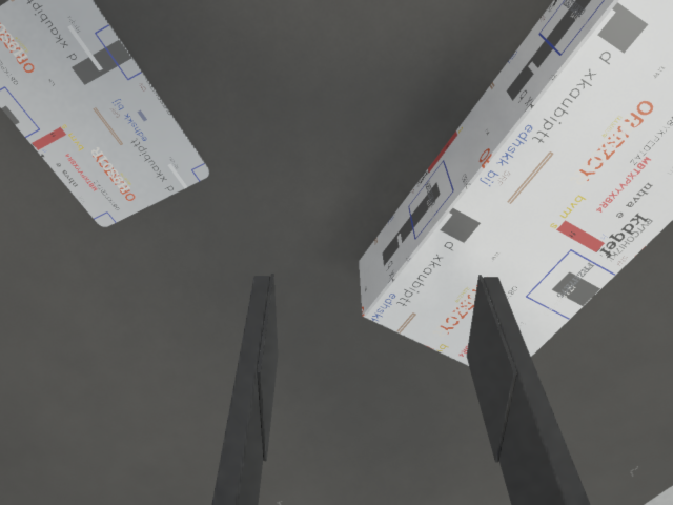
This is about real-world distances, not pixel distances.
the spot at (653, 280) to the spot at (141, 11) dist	233 mm
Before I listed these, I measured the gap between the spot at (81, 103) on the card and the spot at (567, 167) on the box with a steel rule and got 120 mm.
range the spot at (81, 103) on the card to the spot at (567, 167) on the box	120 mm
